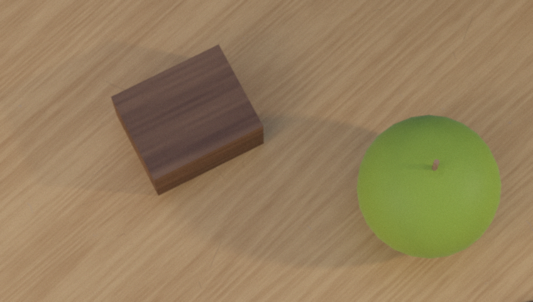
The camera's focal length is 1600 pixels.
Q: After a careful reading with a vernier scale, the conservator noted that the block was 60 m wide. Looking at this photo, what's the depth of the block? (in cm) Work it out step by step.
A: 60 m can't be right, so I'll go by the picture.
True size ≈ 6.0 cm
Edges: (133, 147), (244, 91)
Size in the image = √((244 - 133)² + (147 - 91)²) = 124 px
Distance from the camera = focal length × true size / size in the image = 1600 × 6.0 / 124 = 77.4 cm
